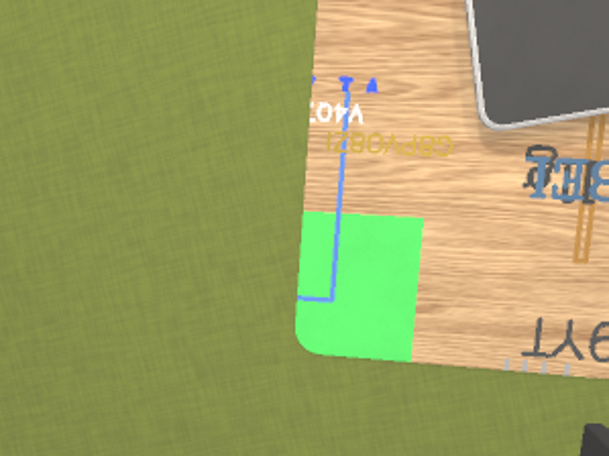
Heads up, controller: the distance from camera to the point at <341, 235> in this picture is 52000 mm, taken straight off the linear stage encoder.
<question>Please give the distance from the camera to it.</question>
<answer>It looks closer to 372 mm, so I'd double-check that 52000 mm.</answer>
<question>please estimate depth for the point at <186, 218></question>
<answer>~377 mm</answer>
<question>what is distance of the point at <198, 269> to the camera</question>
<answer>~377 mm</answer>
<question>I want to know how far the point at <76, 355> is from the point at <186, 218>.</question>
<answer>~91 mm</answer>
